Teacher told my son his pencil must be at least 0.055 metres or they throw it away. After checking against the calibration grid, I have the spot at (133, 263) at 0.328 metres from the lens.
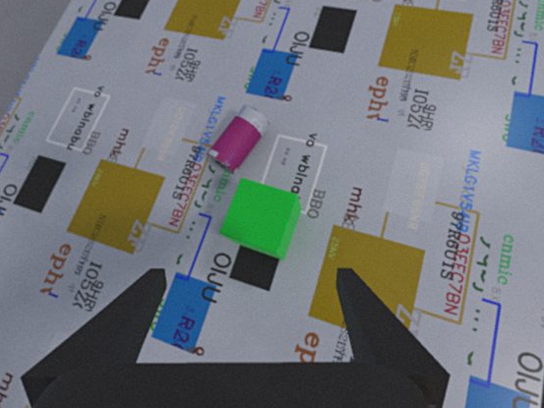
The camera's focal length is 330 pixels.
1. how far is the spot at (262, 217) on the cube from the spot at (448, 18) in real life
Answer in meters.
I get 0.297 metres.
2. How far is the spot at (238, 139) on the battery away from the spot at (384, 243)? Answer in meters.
Straight line: 0.163 metres.
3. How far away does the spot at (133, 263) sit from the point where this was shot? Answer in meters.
The camera is 0.328 metres from the spot at (133, 263).
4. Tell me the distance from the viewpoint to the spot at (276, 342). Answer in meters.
That's 0.29 metres.
